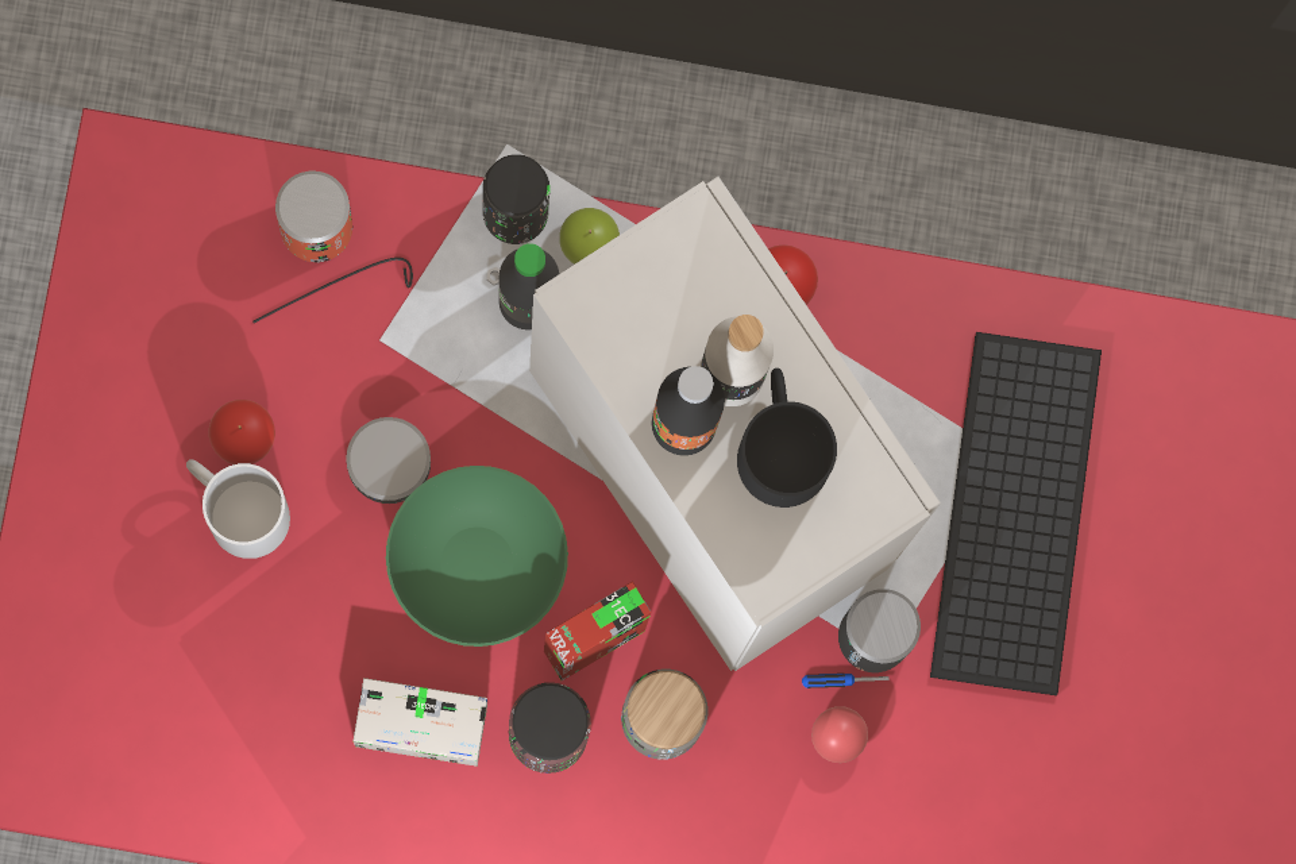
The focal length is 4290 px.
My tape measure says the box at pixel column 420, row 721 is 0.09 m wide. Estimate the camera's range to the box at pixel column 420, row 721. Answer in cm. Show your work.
True size: about 9.0 cm (as stated)
Opposite edges: (415, 755), (425, 689)
Apparent size = sqrt((425 - 415)^2 + (755 - 689)^2) = 67 px
Distance from the camera = focal length * true size / apparent size = 4290 * 9.0 / 67 = 576.3 cm
